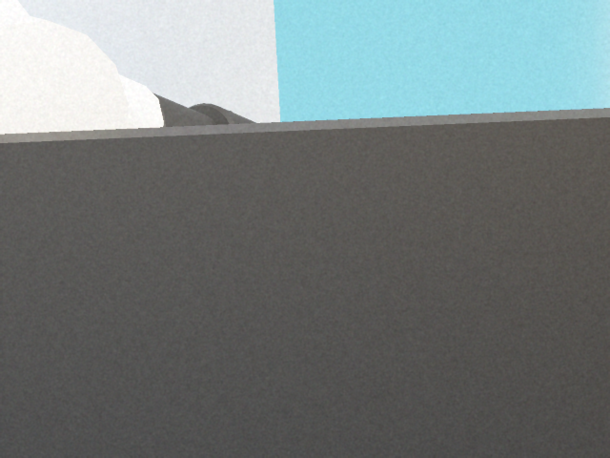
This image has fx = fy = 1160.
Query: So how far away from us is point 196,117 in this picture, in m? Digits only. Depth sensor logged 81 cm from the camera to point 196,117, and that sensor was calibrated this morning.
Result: 0.81
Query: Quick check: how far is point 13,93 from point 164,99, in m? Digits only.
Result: 0.145
